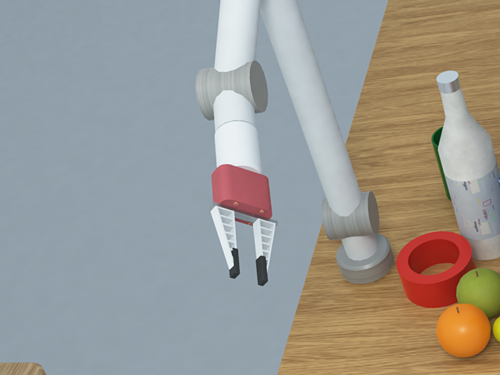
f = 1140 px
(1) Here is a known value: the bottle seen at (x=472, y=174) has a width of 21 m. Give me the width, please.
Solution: That 21 m doesn't fit this picture. I'd estimate 0.07 m.
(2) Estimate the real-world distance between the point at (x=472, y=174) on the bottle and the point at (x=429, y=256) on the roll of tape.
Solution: 0.17 m
